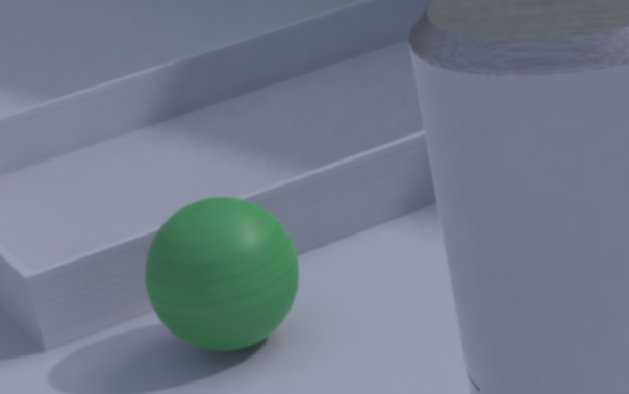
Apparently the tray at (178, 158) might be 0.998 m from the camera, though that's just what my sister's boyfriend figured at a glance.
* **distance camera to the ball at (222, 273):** 0.46 m
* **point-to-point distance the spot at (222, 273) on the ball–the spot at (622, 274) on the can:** 0.177 m
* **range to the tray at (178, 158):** 0.634 m
